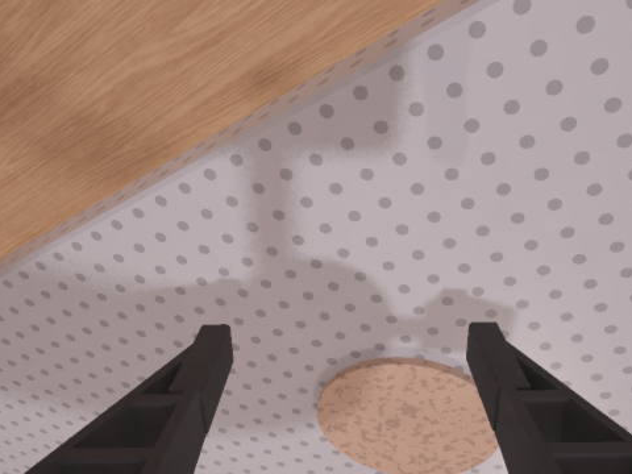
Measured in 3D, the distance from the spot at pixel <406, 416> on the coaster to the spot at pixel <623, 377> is 9.2 cm.
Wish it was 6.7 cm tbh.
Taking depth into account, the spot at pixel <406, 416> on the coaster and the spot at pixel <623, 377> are 9.2 cm apart.
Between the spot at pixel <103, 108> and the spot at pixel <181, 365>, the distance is 100.8 cm.
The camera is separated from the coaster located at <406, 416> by 23 cm.
